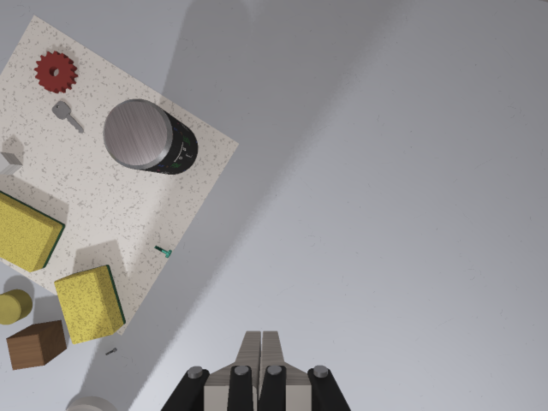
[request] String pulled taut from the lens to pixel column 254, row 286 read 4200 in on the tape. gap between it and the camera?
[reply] It looks closer to 16.9 in, so I'd double-check that 4200 in.
